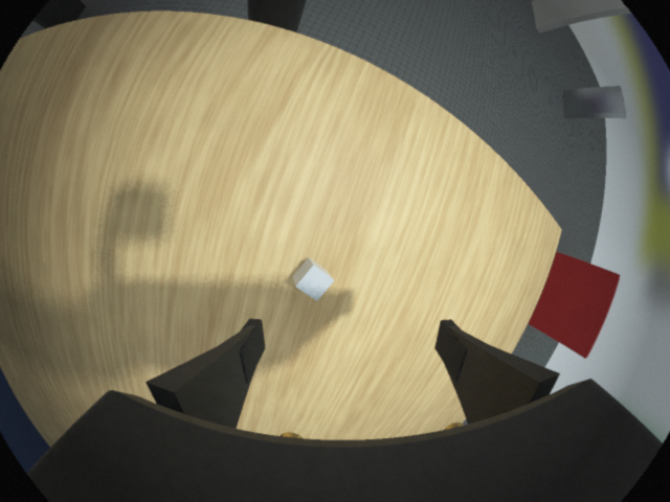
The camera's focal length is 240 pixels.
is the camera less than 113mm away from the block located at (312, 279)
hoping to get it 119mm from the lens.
No
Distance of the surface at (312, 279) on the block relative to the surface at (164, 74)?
196mm
